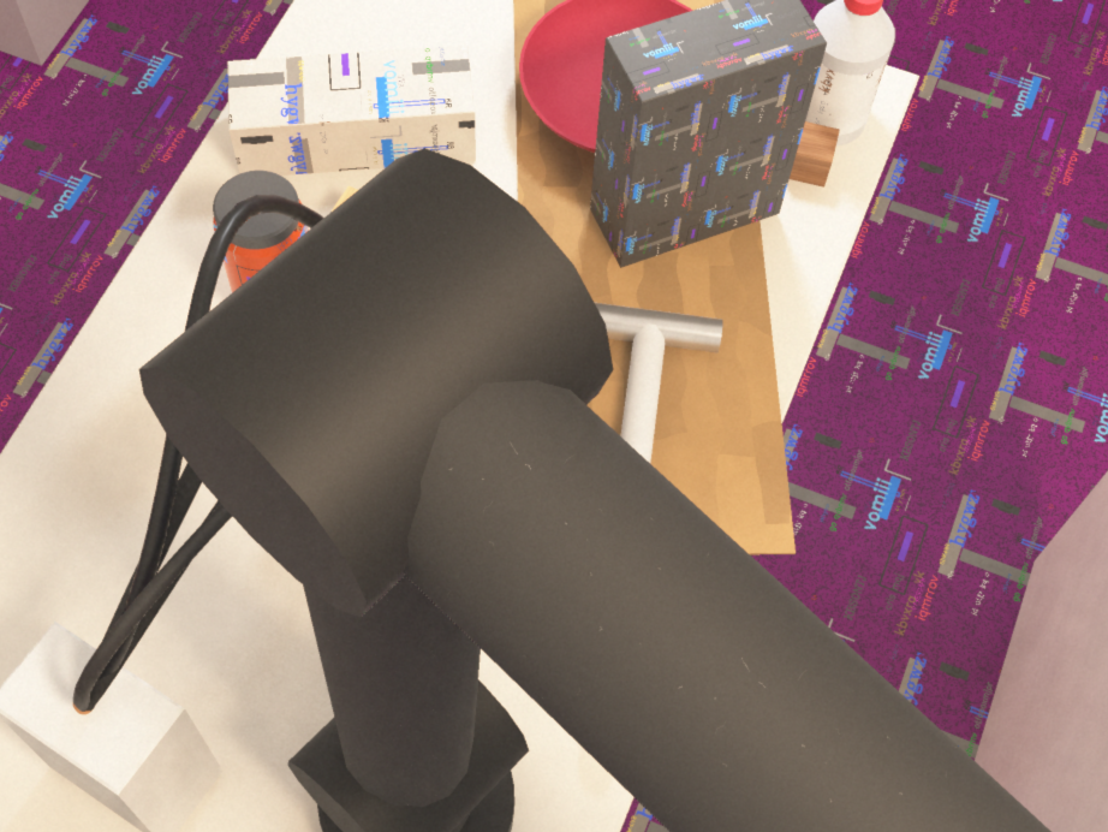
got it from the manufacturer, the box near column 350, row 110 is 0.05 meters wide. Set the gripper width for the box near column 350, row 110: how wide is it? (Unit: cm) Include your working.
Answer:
Actual size ≈ 5.0 cm (your figure)
No estimate is needed, so the answer is 5.0 cm.
